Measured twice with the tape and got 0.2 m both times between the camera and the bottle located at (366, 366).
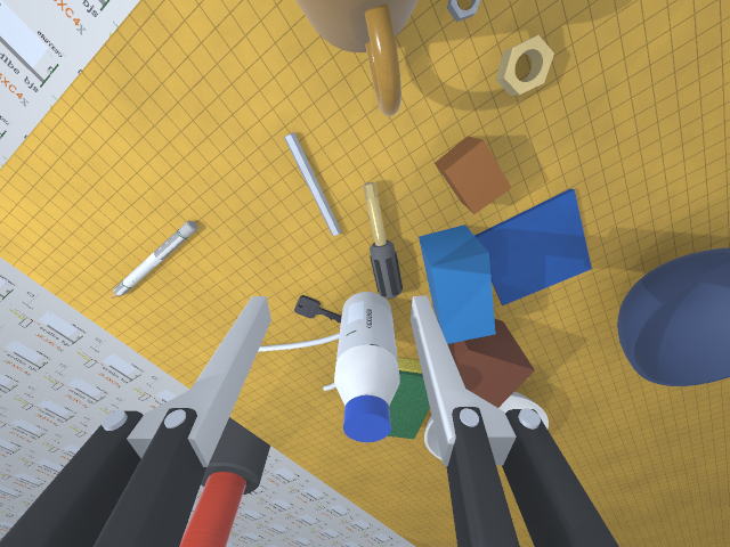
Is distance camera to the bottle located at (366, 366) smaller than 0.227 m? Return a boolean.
True
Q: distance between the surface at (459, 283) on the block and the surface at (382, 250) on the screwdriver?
0.065 m.
